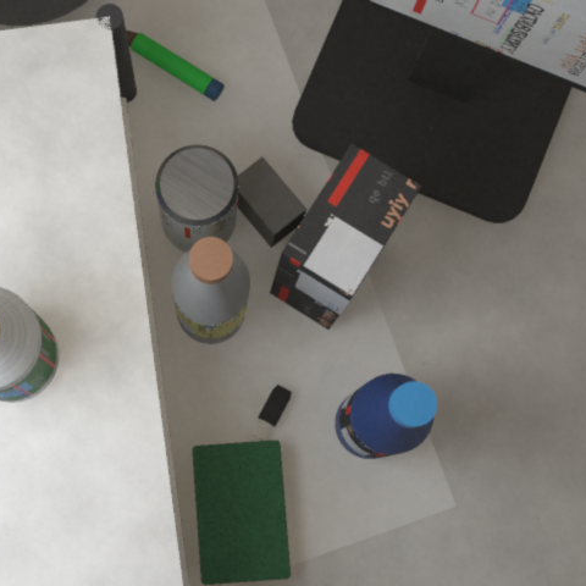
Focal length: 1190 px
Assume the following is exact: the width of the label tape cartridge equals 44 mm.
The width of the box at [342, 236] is 60 mm.
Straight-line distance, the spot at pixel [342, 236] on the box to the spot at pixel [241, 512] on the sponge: 257 mm.
